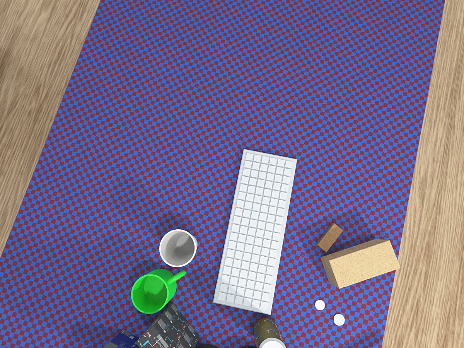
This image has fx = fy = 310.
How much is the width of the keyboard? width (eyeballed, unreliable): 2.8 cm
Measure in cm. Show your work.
Distance ≈ 70.9 cm
Endpoints: (228, 226), (283, 237)
Size in pixels = √((283 - 228)² + (237 - 226)²) = 56 px
Real size = distance × size in pixels / focal length = 70.9 × 56 / 310 = 12.8 cm
